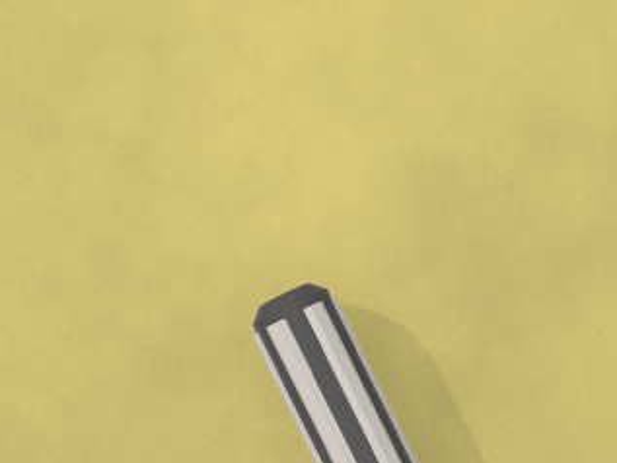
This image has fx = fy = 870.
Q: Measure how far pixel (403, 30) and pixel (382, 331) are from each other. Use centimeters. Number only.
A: 7
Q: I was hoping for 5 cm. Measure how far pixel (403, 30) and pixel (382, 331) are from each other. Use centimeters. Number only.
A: 7
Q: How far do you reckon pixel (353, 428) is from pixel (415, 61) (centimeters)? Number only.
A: 8.5
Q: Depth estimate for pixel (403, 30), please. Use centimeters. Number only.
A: 20.3
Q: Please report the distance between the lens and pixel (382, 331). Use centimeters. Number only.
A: 19.9
